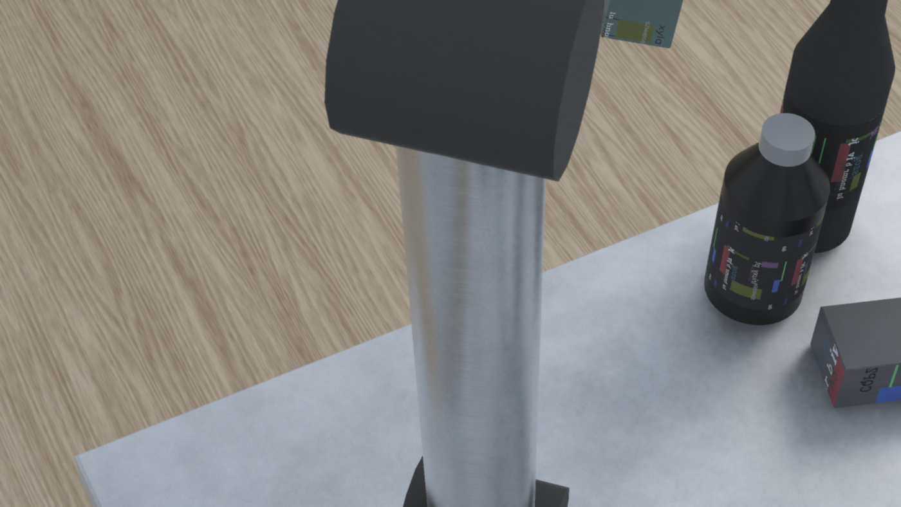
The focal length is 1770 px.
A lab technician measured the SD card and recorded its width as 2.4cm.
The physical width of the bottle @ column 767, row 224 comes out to 6cm.
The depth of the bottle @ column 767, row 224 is 102.2cm.
